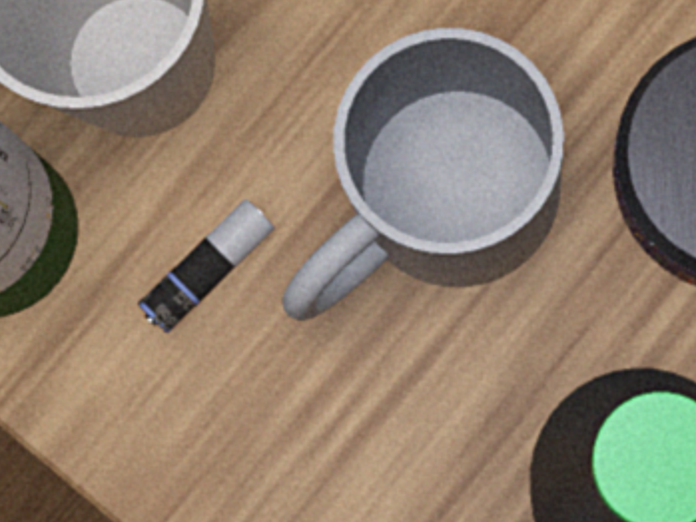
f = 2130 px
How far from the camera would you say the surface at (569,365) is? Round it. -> Estimated at 71 cm.
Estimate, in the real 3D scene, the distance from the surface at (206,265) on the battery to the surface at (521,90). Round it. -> I'd say 12 cm.
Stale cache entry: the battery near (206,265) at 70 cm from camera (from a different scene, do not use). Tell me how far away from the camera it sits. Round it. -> Roughly 71 cm from the viewpoint.
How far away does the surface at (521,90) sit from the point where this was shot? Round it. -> Close to 68 cm.
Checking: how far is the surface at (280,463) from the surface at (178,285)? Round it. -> Close to 7 cm.
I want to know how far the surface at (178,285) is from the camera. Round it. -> 71 cm.
